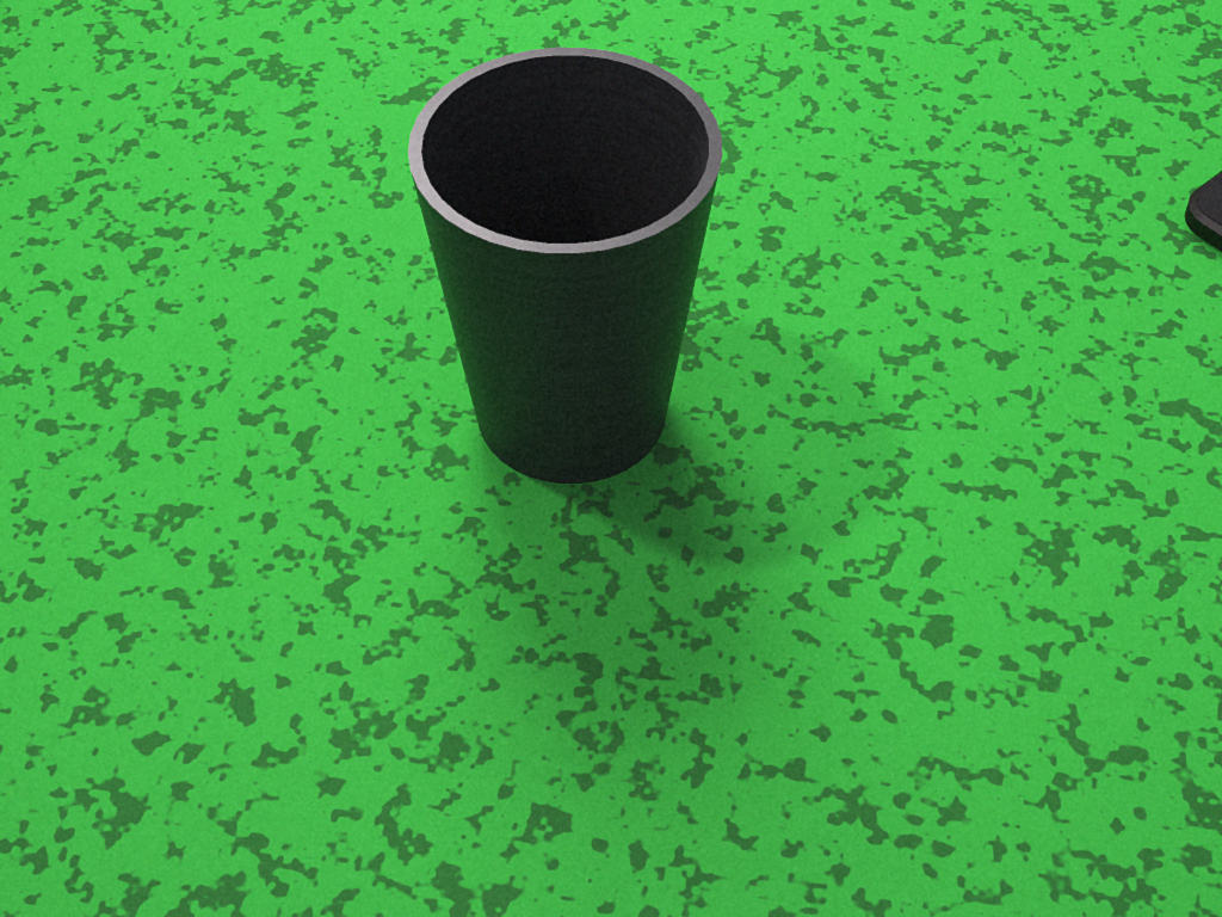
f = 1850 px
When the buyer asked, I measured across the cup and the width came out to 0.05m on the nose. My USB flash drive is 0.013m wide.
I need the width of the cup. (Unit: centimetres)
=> 5
